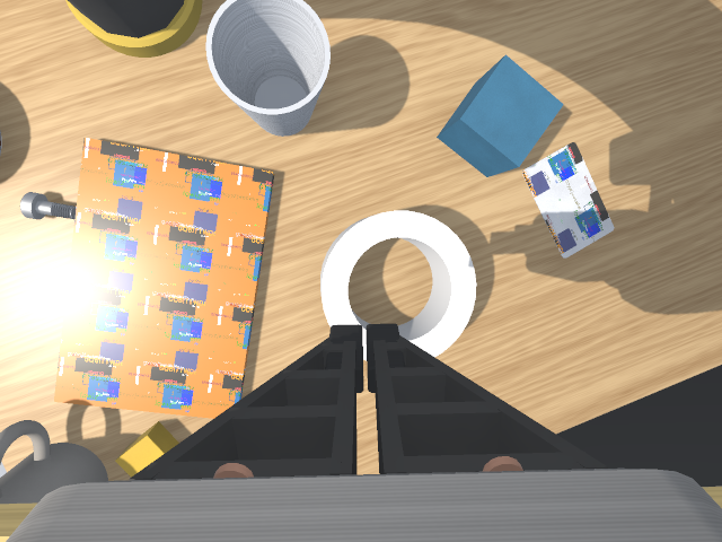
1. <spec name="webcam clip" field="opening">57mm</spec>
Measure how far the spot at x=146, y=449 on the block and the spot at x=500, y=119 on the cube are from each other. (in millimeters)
about 354mm
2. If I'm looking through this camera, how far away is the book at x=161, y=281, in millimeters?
about 311mm
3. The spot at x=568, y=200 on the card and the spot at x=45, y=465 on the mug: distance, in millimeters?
about 455mm
